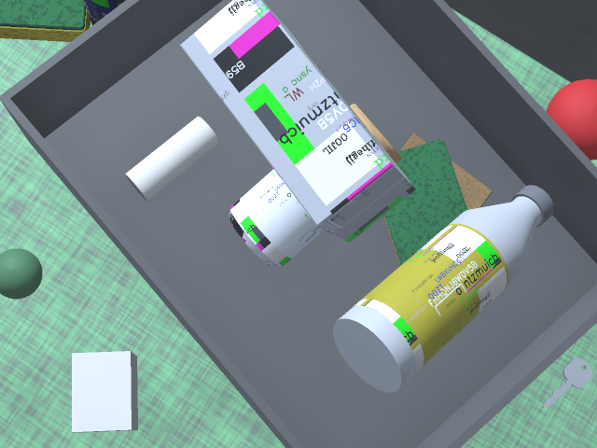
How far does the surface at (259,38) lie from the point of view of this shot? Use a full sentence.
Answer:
The camera sees the surface at (259,38) at a depth of 27.8 in.
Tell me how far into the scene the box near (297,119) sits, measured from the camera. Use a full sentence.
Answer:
The distance from the camera to the box near (297,119) is 27.2 in.
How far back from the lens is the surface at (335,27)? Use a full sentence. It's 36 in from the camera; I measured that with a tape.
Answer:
The depth of the surface at (335,27) is 36 in.
